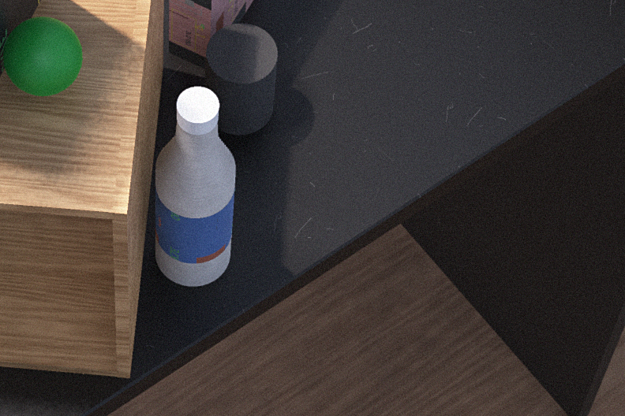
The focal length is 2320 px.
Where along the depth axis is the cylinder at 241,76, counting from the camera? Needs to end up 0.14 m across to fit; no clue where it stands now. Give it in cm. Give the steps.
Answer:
Physical size ≈ 5.5 cm
Opposite edges: (205, 77), (275, 80)
Apparent size = sqrt((275 - 205)^2 + (80 - 77)^2) = 70 px
Distance from the camera = focal length * physical size / apparent size = 2320 * 5.5 / 70 = 182.3 cm
